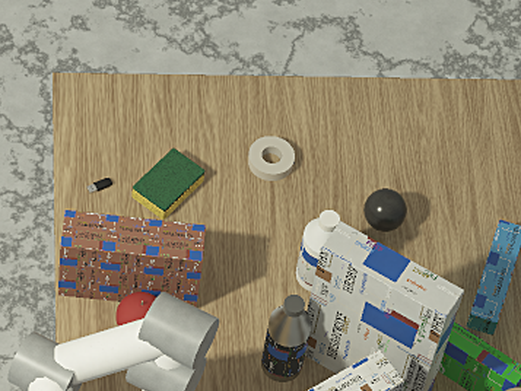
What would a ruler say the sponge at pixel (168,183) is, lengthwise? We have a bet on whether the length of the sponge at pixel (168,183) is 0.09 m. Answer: about 0.1 m
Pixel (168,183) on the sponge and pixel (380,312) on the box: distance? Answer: about 0.47 m
